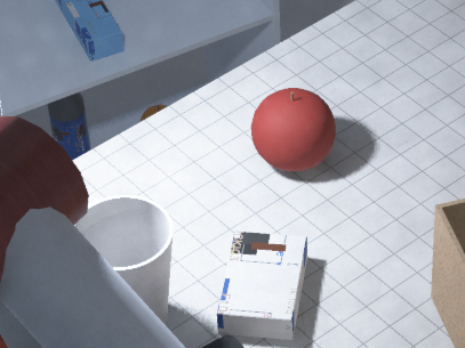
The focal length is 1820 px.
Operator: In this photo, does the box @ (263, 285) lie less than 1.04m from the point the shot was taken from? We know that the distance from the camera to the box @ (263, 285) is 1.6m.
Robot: No.
